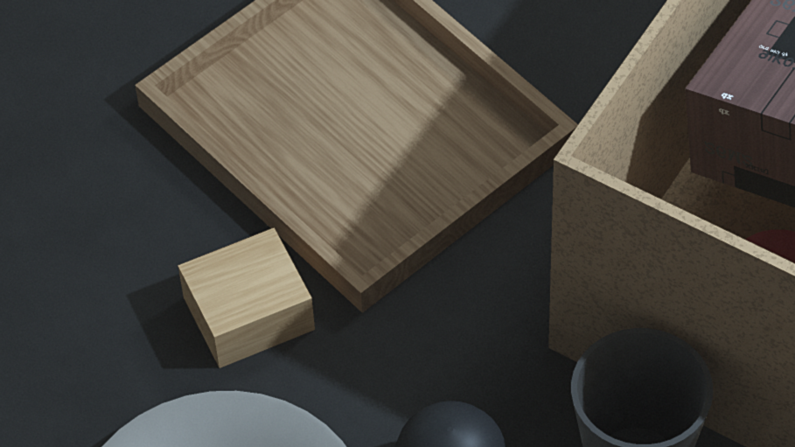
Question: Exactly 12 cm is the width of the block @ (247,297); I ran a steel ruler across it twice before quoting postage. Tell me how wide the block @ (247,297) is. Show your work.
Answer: Physical size = 12.0 cm, as given
Answer: 12.0 cm
